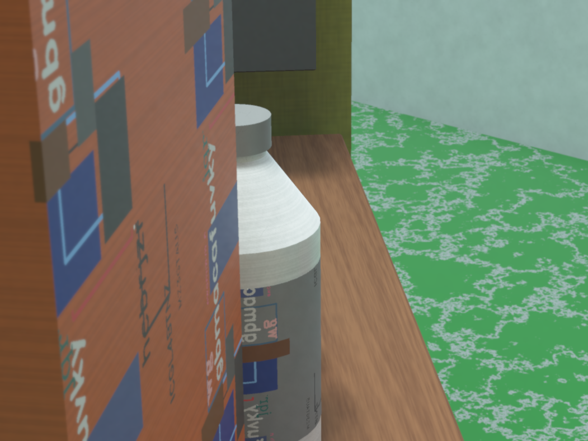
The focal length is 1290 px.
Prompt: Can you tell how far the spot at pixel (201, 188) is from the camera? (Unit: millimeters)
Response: 421mm

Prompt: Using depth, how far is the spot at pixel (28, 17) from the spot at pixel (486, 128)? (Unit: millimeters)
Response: 3357mm

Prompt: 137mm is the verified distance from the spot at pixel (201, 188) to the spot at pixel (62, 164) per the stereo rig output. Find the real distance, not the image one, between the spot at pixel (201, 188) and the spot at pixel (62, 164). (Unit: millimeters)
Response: 137mm

